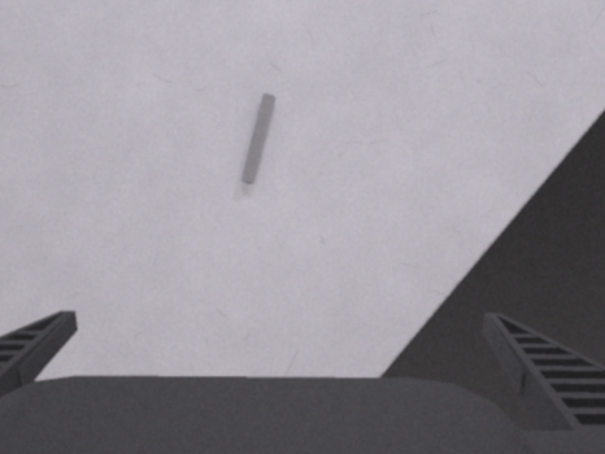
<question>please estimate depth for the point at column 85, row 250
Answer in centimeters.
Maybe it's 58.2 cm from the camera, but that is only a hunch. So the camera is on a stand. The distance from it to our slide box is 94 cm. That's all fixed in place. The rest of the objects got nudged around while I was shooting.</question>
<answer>35.9 cm</answer>
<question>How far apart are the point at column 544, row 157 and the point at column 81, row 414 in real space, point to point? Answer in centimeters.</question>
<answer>38 cm</answer>
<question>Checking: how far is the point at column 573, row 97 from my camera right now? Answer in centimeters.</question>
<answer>39.6 cm</answer>
